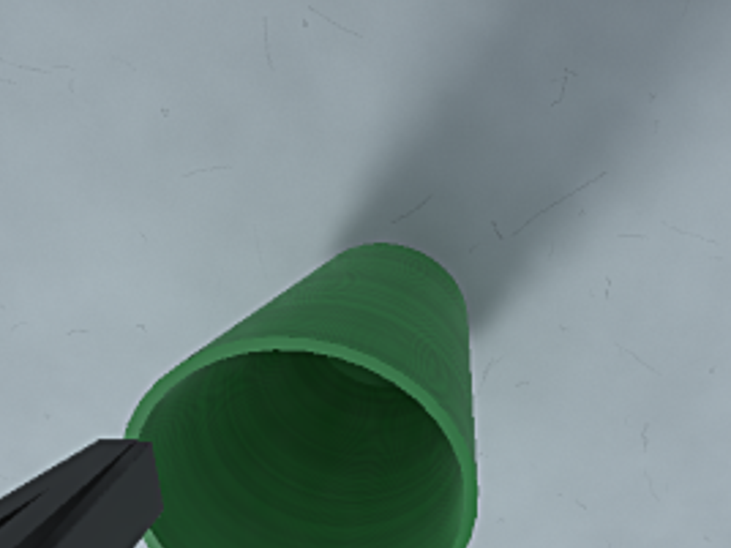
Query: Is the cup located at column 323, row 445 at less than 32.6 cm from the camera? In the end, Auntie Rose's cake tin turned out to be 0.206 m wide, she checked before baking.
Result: Yes.
